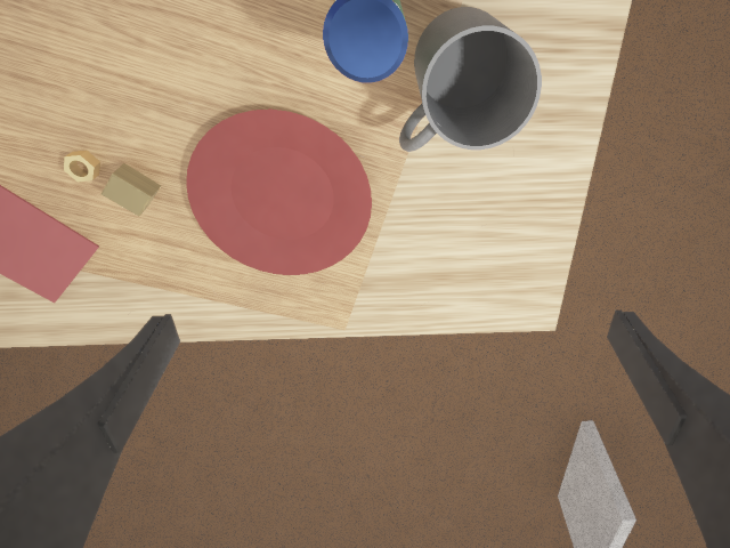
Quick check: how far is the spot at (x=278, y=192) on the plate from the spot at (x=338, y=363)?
about 138.1 cm
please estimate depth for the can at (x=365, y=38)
about 29.8 cm
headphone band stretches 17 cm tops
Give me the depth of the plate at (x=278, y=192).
about 50.3 cm
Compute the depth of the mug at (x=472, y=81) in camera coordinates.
about 43.2 cm
